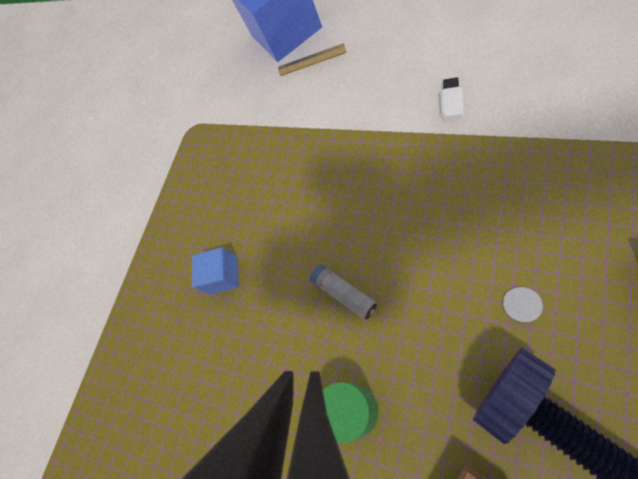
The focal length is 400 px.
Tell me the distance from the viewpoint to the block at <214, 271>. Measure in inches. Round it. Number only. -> 12
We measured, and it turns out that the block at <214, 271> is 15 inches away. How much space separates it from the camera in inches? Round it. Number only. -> 15
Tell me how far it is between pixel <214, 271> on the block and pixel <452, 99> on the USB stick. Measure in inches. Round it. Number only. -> 11
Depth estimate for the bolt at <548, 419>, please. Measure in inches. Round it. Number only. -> 10
